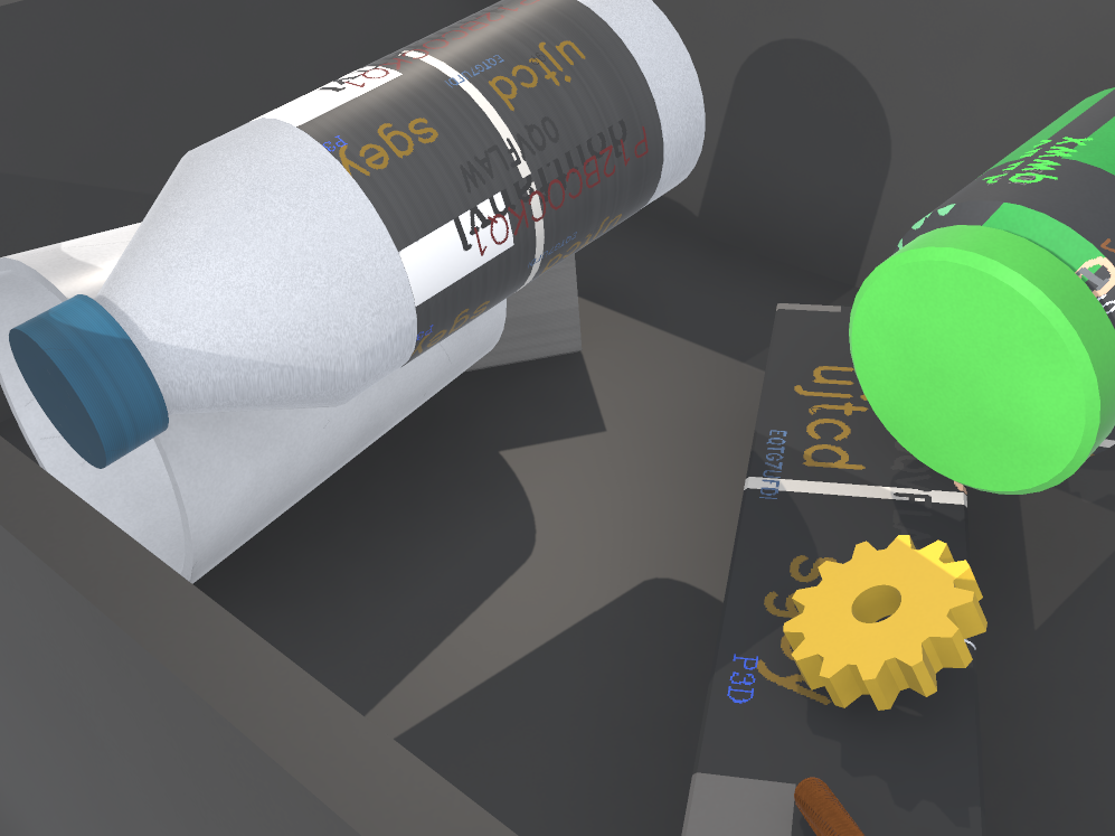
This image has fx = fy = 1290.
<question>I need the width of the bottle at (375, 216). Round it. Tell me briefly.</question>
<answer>Around 6 centimeters across.</answer>
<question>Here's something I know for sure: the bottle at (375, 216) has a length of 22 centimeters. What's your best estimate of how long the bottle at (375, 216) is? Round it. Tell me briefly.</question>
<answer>22 centimeters, going by the figure you gave.</answer>
